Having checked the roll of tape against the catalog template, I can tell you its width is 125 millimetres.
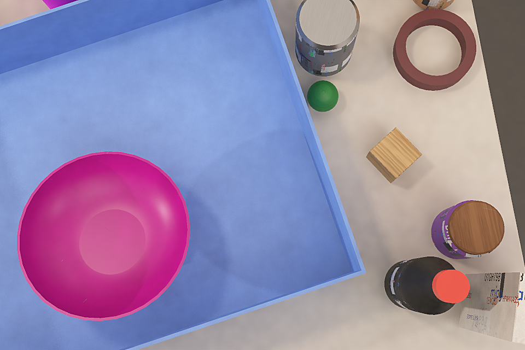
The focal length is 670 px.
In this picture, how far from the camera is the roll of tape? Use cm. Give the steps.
Actual size ~ 12.5 cm (given)
Opposite edges: (404, 78), (463, 19)
Size in the image = sqrt((463 - 404)**2 + (78 - 19)**2) = 83 px
Distance from the camera = focal length * actual size / size in the image = 670 * 12.5 / 83 = 100.9 cm
